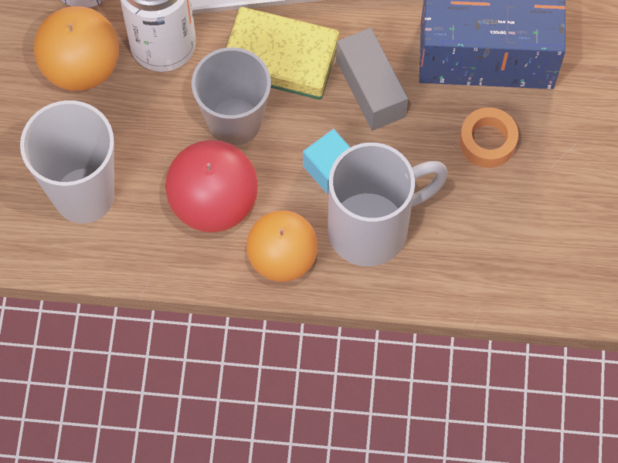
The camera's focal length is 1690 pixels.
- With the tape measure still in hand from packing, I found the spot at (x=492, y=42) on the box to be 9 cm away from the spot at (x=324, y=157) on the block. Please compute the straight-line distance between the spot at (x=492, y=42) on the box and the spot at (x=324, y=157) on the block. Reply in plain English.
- 9 cm, as you mentioned.
